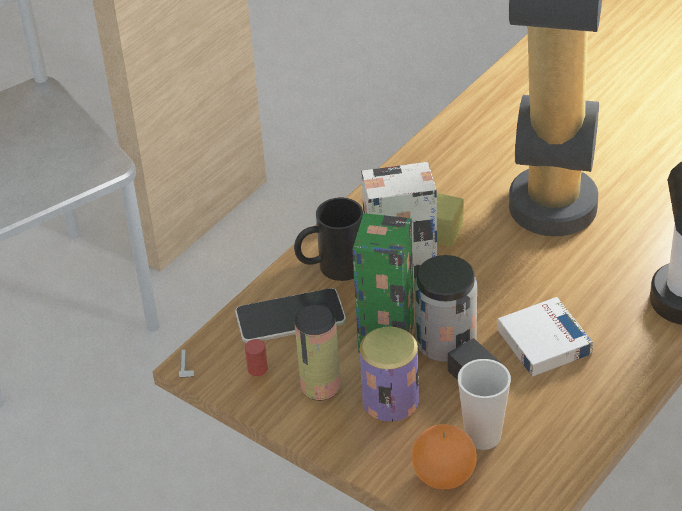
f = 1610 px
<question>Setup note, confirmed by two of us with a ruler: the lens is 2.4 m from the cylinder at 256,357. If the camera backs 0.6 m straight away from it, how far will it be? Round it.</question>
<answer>That would be 3 m.</answer>
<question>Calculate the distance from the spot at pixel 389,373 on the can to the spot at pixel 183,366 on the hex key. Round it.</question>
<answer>Straight line: 0.3 m.</answer>
